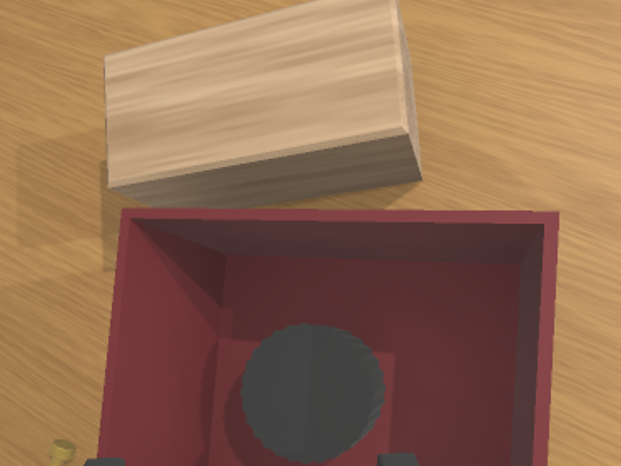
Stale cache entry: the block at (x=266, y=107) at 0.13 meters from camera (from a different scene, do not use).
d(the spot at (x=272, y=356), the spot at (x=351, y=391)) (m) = 0.03
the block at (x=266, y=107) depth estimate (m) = 0.16
